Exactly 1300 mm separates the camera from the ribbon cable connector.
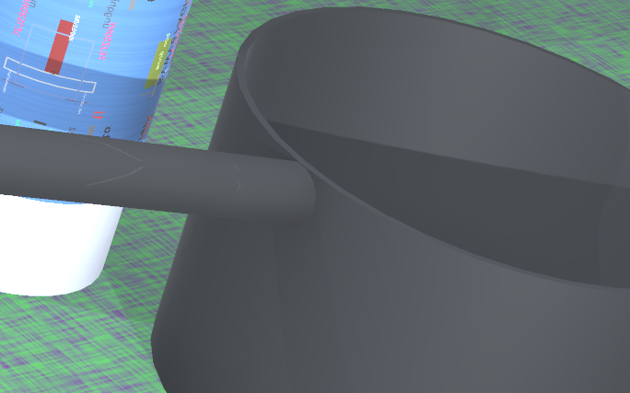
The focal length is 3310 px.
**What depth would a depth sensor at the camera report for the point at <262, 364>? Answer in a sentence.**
In camera coordinates, the point at <262, 364> has a depth of 1141 mm.

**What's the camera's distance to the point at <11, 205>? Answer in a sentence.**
In camera coordinates, the point at <11, 205> has a depth of 1196 mm.

